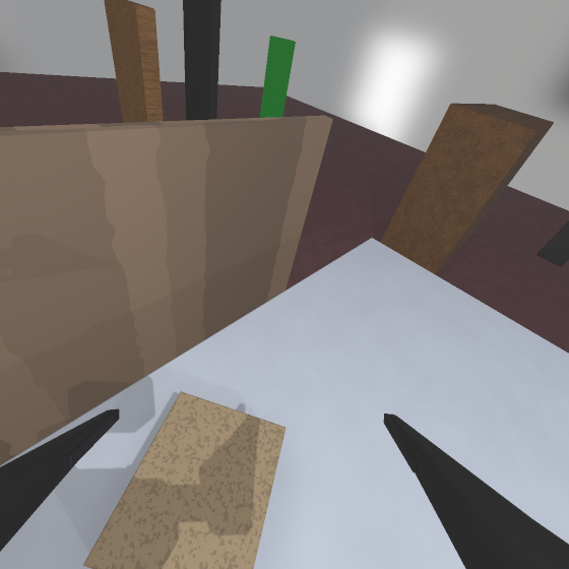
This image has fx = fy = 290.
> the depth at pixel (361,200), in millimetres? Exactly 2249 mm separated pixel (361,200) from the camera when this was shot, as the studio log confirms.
2249 mm
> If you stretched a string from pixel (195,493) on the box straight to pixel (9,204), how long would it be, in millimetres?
Approximately 291 mm
